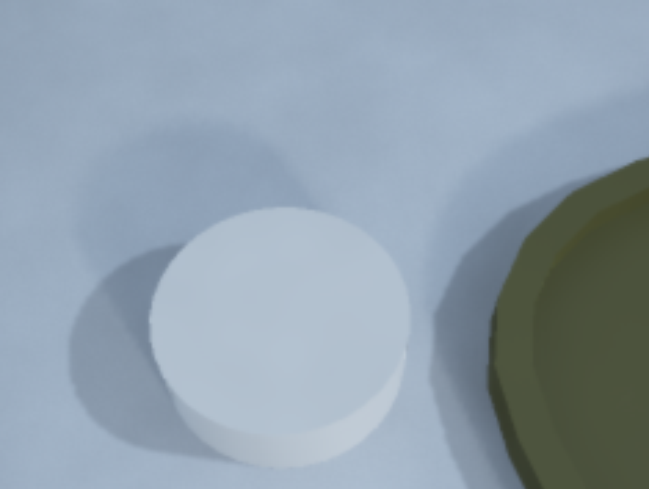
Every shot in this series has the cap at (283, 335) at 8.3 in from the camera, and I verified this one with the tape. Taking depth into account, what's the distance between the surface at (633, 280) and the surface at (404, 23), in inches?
4.6
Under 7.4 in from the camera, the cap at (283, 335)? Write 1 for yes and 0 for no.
0
